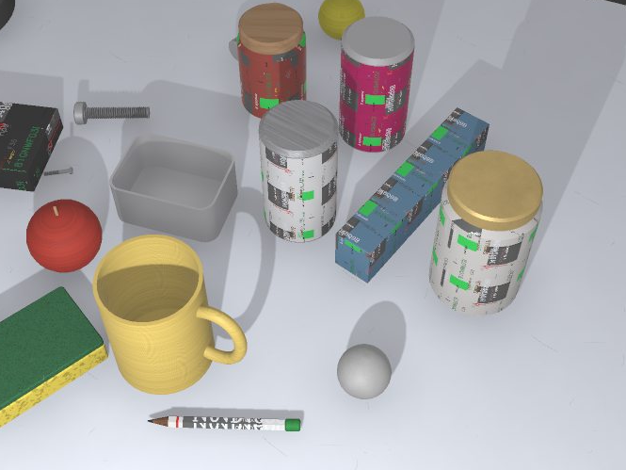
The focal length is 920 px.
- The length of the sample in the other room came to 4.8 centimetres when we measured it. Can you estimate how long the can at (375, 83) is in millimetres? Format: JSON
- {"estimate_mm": 132}
